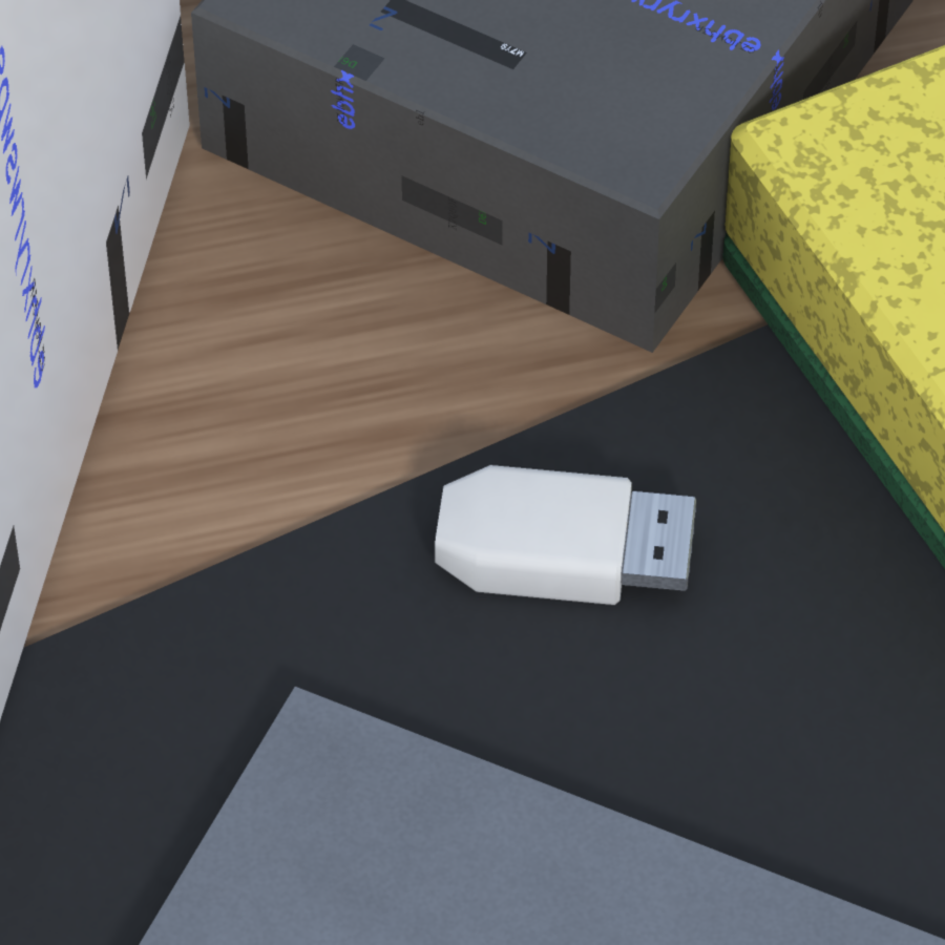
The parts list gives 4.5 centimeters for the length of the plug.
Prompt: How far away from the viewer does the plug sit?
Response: 73.6 centimeters from the camera.

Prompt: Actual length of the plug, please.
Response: The answer is 4.5 centimeters.

